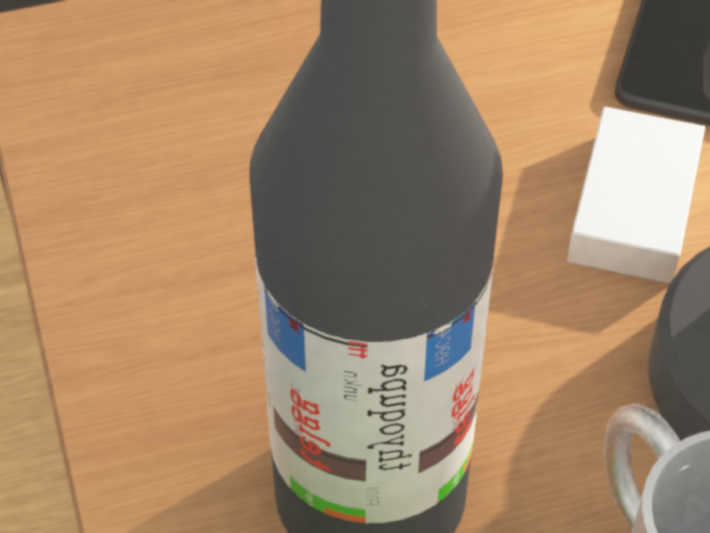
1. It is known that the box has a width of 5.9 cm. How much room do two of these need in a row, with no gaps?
11.8 cm
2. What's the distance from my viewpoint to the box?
86.1 cm
